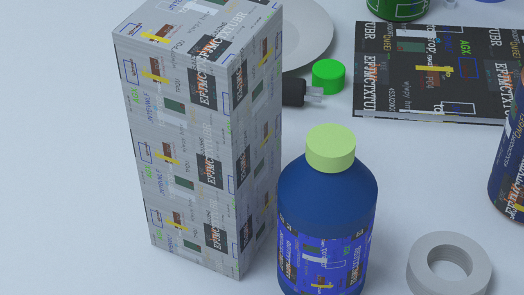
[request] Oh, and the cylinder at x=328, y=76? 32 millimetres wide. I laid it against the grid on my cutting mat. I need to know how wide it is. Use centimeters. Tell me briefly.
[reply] 3.2 cm wide.
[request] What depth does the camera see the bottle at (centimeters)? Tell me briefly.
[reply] The camera is 46.4 cm from the bottle.
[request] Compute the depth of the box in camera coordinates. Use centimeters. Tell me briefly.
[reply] That's 45 cm.
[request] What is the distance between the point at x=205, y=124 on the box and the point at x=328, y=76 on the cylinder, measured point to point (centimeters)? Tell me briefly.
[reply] 27.2 cm
